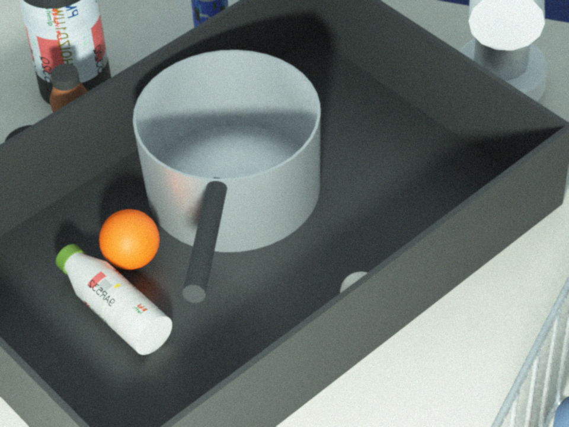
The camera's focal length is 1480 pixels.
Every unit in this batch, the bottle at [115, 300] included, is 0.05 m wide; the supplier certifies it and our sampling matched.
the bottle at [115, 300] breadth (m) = 0.05
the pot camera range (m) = 1.84
